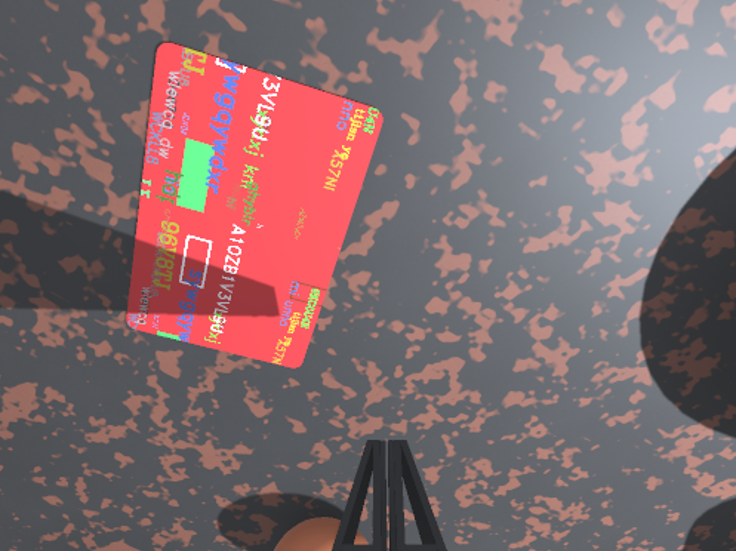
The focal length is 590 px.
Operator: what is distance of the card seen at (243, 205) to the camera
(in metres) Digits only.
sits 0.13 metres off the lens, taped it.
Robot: 0.13
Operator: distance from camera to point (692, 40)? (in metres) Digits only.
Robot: 0.11
